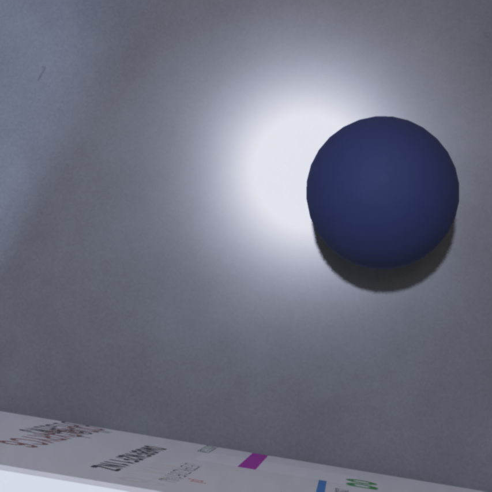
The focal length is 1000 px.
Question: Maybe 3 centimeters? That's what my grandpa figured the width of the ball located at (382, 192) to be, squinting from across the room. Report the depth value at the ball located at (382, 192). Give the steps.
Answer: Real size ≈ 3.8 cm
Opposite edges: (306, 192), (458, 192)
Apparent size = 458 − 306 = 152 px
Distance from the camera = focal length × real size ÷ apparent size = 1000 × 3.8 ÷ 152 = 25.0 cm
